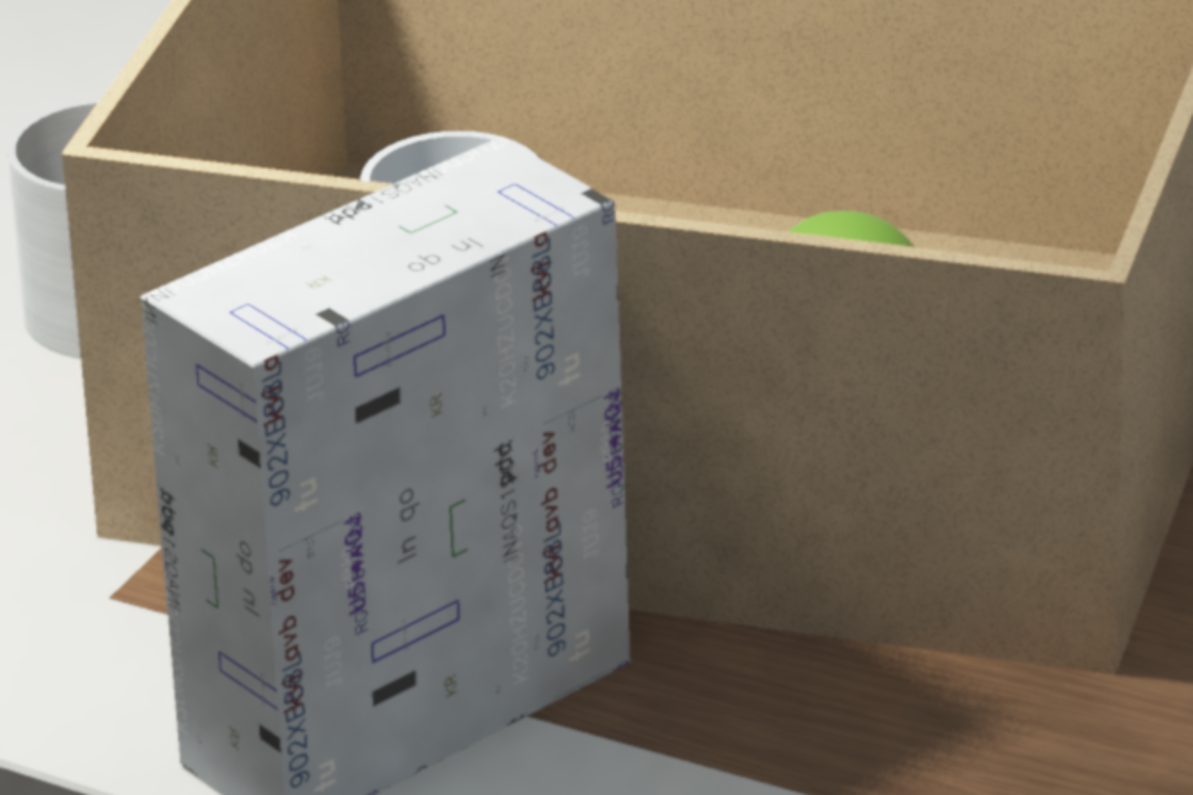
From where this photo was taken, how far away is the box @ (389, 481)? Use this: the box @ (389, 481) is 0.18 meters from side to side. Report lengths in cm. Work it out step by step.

Real span: about 18.0 cm (as stated)
Opposite edges: (158, 508), (621, 469)
Apparent span = sqrt((621 - 158)^2 + (508 - 469)^2) = 465 px
Focal length: about 5950 px
Distance from the camera = focal length * real span / apparent span = 5950 * 18.0 / 465 = 230.3 cm
